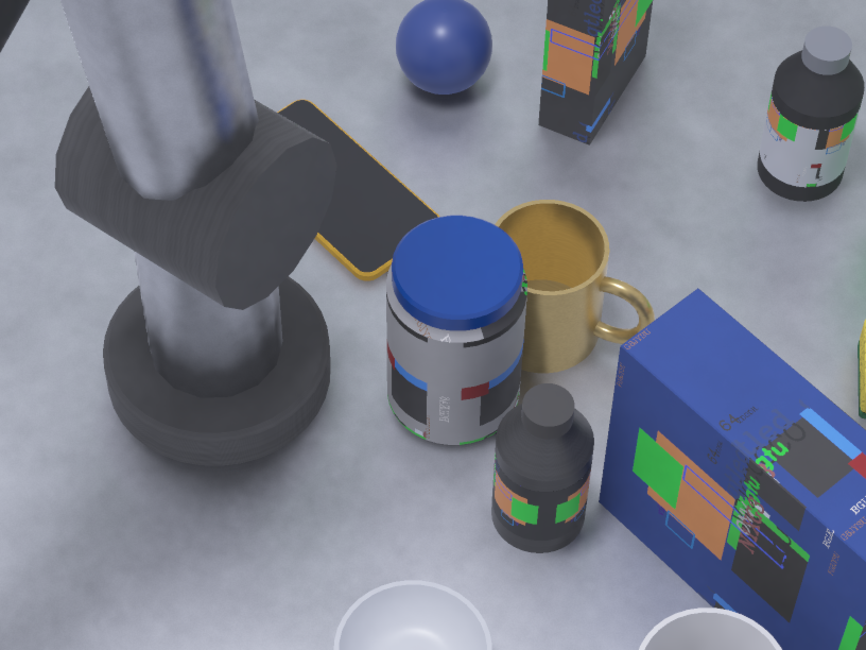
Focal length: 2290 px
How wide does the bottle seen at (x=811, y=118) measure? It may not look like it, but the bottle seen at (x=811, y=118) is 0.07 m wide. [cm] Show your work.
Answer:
True size = 7.0 cm (given)
There's nothing to calculate: the width is 7.0 cm.
